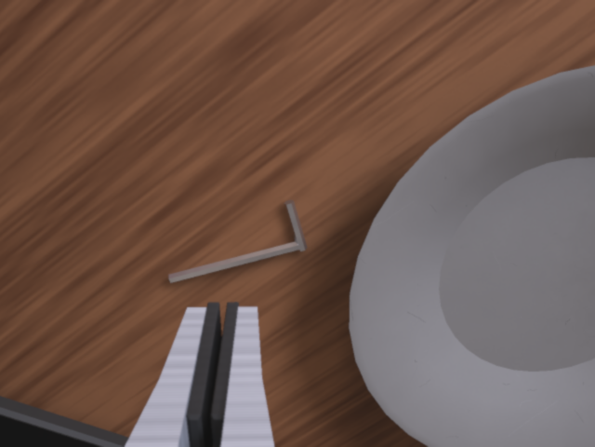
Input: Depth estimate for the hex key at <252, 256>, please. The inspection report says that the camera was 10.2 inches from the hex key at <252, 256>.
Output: According to the information above, 10.2 inches.
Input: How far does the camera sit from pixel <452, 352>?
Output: 11.1 inches from the camera.
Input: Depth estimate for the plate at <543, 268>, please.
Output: 10.5 inches from the camera.
